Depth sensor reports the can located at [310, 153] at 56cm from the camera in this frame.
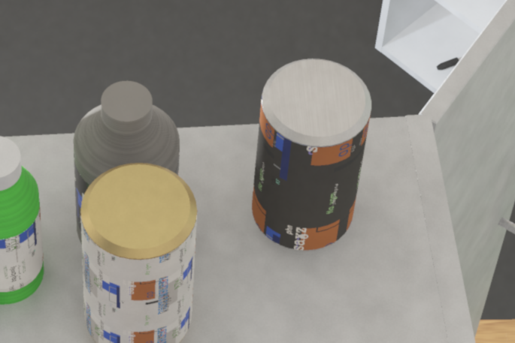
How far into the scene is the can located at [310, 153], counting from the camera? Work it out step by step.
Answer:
Distance = 56.0 cm (from the question)
So the depth is 56.0 cm.
